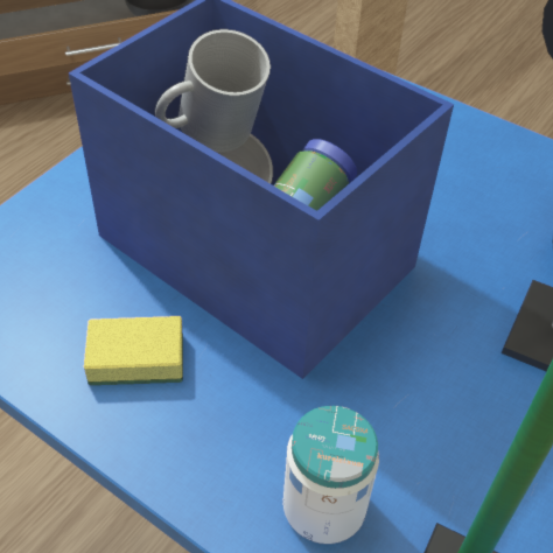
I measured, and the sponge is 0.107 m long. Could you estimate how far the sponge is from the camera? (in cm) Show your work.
True size: about 10.7 cm, as given
Endpoints: (86, 352), (183, 349)
Size in pixels = sqrt((183 - 86)^2 + (352 - 349)^2) = 97 px
Focal length: about 810 px
Distance = focal length * true size / size in pixels = 810 * 10.7 / 97 = 89.4 cm
